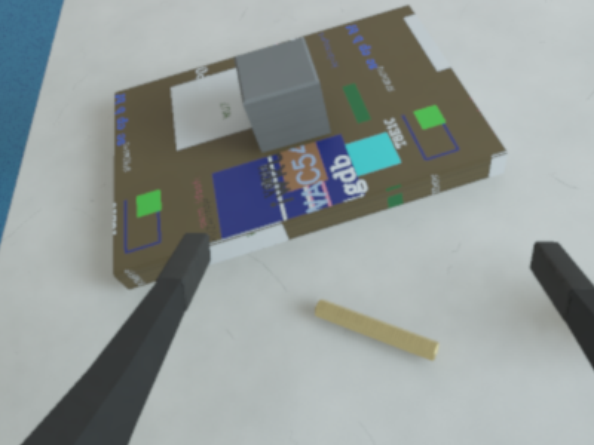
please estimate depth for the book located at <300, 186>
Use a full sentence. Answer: The camera sees the book located at <300, 186> at a depth of 0.255 metres.
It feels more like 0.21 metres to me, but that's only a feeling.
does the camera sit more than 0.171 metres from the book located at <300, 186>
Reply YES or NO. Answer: YES
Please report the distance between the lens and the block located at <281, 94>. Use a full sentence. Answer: Relative to the camera, the block located at <281, 94> sits at a depth of 0.24 metres.
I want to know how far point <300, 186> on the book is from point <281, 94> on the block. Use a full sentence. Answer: Measured point to point, point <300, 186> on the book and point <281, 94> on the block are 0.047 metres apart.
